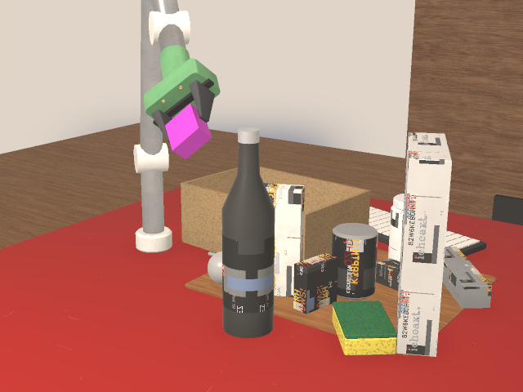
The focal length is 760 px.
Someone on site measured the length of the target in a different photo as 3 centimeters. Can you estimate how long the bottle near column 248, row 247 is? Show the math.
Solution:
Depth ≈ 108.0 cm
Edges: (248, 127), (248, 337)
Span in pixels = 337 - 127 = 210 px
Real span = depth * span in pixels / focal length = 108.0 * 210 / 760 = 29.8 cm
